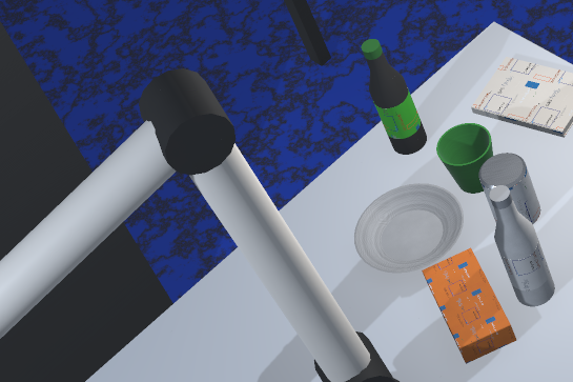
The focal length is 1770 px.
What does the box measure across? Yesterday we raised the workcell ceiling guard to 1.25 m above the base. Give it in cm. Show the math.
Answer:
Distance: about 263.3 cm
Edges: (443, 317), (493, 293)
Apparent size = sqrt((493 - 443)^2 + (317 - 293)^2) = 55 px
True size = distance * apparent size / focal length = 263.3 * 55 / 1770 = 8.2 cm
